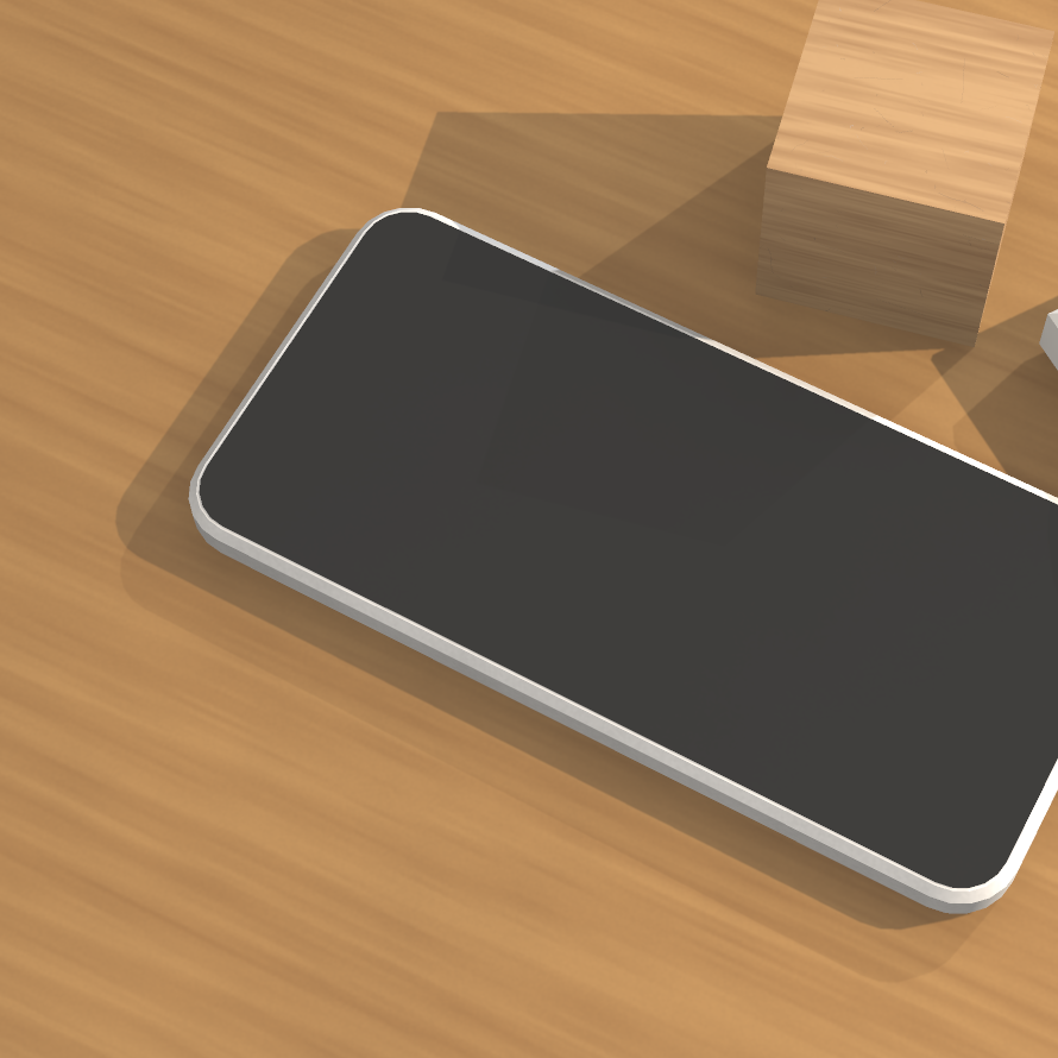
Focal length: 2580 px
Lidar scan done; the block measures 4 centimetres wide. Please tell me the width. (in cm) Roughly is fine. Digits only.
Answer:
4
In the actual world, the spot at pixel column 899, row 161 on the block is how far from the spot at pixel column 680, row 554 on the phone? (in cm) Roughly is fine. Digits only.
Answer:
7
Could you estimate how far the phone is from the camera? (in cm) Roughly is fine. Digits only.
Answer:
43
